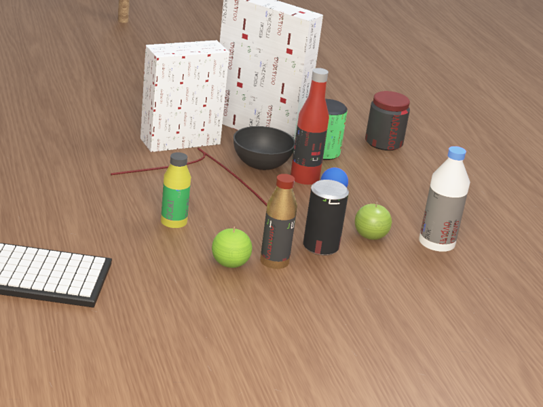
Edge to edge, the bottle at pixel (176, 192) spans 0.05 m.
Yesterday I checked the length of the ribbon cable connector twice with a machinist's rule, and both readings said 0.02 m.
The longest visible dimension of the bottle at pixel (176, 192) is 0.14 m.
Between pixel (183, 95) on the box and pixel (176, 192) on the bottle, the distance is 0.32 m.
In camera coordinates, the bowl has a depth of 2.19 m.
